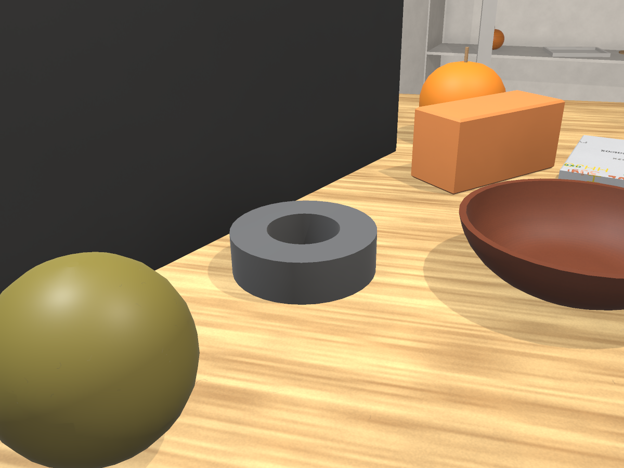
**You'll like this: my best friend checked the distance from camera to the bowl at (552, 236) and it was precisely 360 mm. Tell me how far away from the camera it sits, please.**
360 mm.

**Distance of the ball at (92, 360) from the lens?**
174 mm.

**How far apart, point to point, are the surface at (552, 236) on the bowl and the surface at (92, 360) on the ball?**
285 mm.

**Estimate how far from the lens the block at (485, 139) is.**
442 mm.

